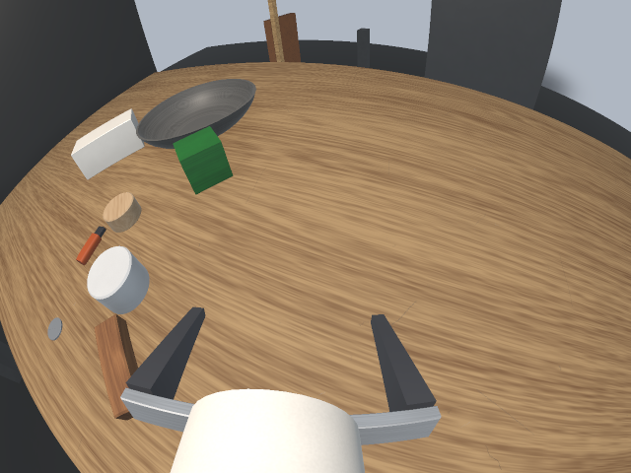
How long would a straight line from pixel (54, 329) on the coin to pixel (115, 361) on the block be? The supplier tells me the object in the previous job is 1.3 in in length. 4.6 in
